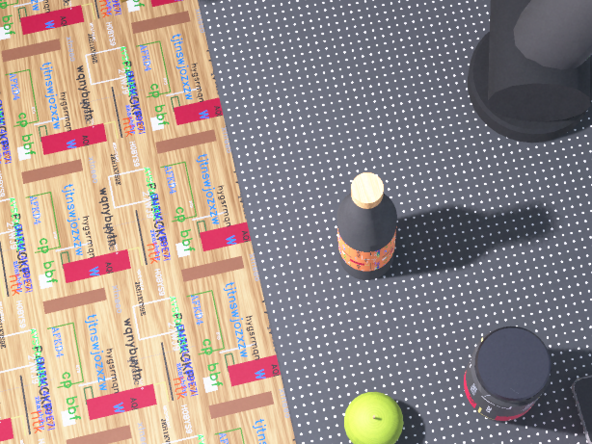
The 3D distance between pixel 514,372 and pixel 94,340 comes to 1 meter.
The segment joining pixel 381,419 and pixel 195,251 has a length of 0.86 meters.
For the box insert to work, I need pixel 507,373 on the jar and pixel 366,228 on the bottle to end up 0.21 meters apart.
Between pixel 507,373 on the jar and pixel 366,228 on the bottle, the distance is 0.19 meters.
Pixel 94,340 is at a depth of 2.1 meters.
